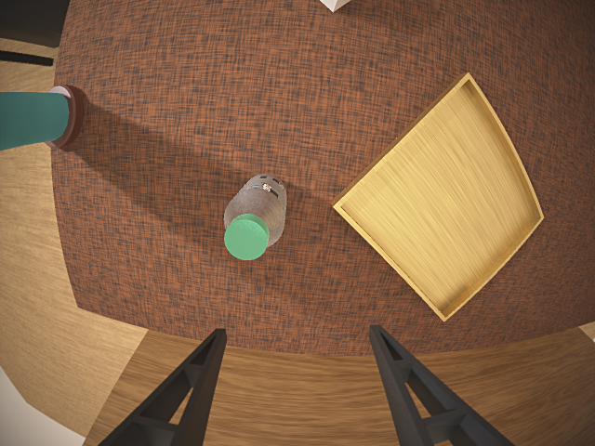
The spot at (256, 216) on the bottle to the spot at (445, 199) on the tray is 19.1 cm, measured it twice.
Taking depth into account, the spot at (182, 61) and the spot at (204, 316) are 26.1 cm apart.
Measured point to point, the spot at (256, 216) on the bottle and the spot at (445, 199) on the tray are 19.1 cm apart.
